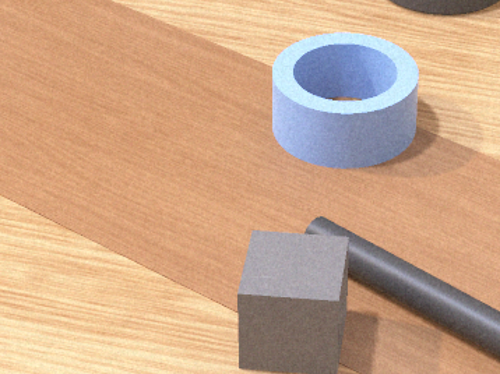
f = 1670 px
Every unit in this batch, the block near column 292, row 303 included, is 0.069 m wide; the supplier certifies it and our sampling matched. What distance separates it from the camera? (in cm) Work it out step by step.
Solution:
Actual span ≈ 6.9 cm, as given
Edges: (237, 298), (347, 306)
Apparent span = √((347 - 237)² + (306 - 298)²) = 110 px
Distance from the camera = focal length · actual span / apparent span = 1670 · 6.9 / 110 = 104.8 cm
